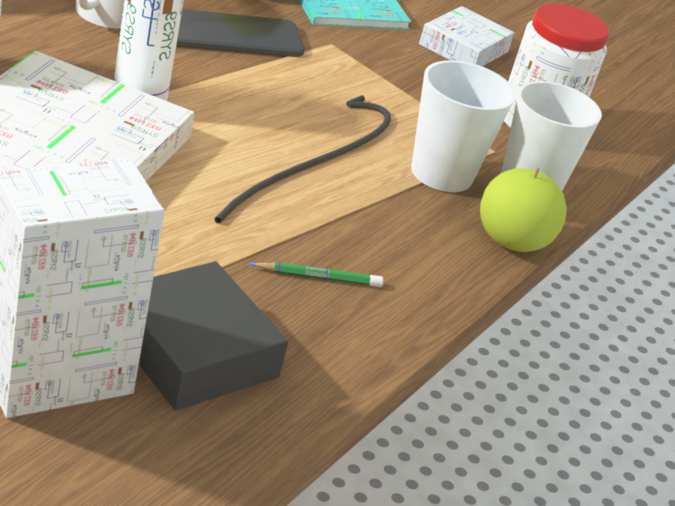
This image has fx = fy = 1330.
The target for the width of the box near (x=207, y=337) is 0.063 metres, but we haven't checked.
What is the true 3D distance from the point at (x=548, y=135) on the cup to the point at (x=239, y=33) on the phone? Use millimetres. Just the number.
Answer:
389
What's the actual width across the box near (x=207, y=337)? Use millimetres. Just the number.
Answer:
97
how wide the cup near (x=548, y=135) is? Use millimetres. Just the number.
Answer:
71
